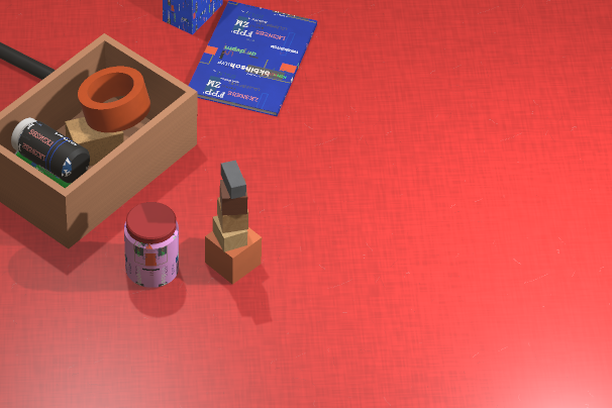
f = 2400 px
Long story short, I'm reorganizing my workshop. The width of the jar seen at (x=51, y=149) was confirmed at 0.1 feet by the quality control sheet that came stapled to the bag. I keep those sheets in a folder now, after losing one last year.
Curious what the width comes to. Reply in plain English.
Based on your figure, 0.1 feet.

